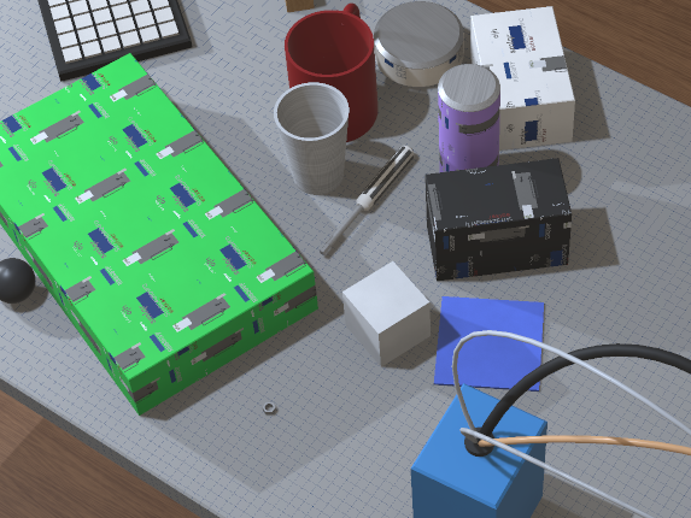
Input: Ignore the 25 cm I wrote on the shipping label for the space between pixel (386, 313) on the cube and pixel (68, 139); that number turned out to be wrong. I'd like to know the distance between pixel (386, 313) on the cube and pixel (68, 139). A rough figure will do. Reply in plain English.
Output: The direct distance between pixel (386, 313) on the cube and pixel (68, 139) works out to 34 cm.
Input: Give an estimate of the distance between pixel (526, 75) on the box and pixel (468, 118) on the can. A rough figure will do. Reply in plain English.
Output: Taking depth into account, pixel (526, 75) on the box and pixel (468, 118) on the can are 13 cm apart.
